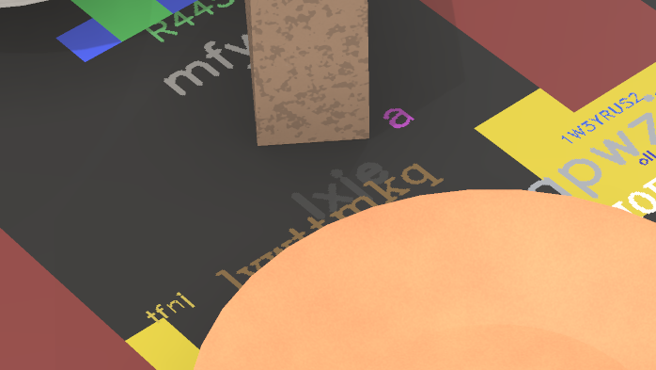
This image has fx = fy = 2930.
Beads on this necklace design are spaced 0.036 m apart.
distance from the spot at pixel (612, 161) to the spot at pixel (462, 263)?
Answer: 0.075 m
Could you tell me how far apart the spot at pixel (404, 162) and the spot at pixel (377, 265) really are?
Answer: 0.062 m
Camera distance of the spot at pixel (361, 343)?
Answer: 0.846 m
